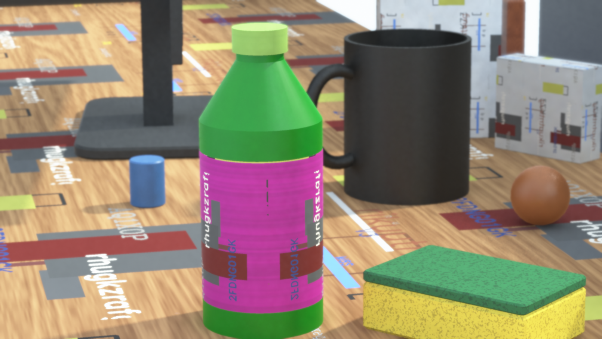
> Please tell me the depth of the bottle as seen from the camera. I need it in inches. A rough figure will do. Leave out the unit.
35
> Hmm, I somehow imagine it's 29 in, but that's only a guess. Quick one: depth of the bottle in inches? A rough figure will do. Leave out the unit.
35
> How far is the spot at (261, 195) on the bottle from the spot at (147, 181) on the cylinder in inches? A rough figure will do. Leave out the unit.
12
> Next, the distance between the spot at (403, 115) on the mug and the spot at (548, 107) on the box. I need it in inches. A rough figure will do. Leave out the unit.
8
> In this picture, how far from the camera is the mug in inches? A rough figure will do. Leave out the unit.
46
